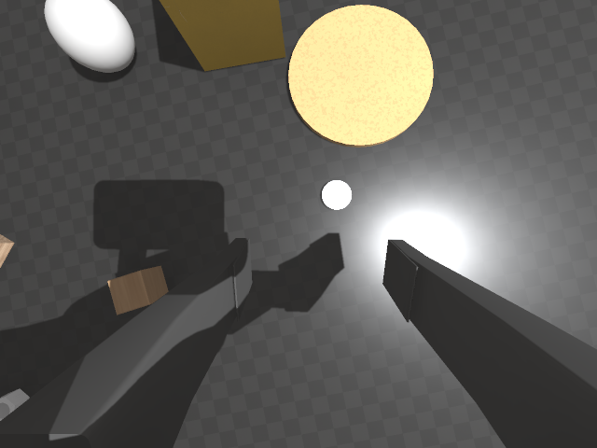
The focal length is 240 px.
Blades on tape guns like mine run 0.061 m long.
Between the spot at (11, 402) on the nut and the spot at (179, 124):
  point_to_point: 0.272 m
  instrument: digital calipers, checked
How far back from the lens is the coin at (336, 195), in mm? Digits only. 201
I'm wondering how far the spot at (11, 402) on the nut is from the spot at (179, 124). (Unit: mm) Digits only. 272
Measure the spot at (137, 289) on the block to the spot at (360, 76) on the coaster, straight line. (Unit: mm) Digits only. 248
